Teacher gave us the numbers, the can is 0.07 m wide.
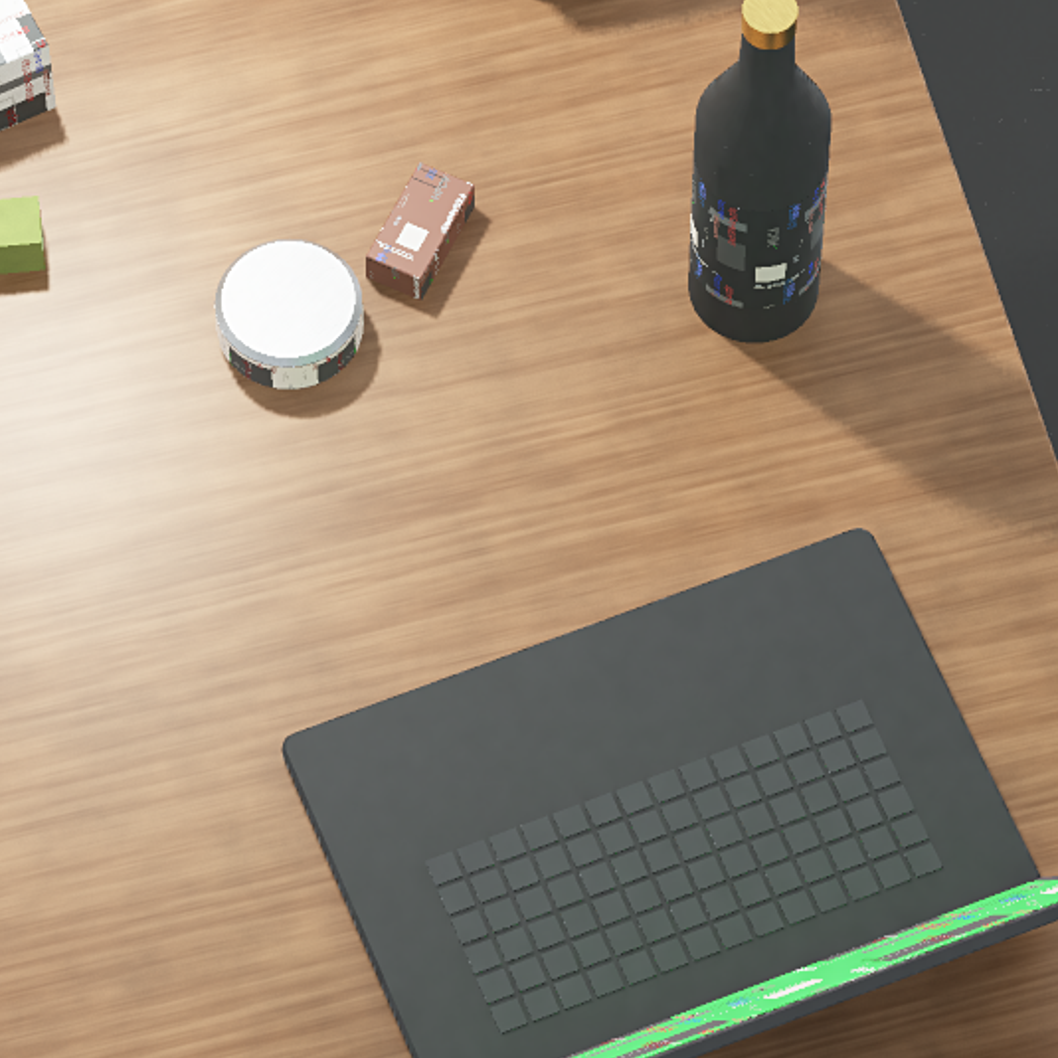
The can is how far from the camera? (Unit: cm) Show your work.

Real span ~ 7.0 cm (given)
Opposite edges: (216, 314), (362, 314)
Span in pixels = 362 - 216 = 146 px
Focal length ~ 6440 px
Depth = focal length * real span / span in pixels = 6440 * 7.0 / 146 = 308.8 cm
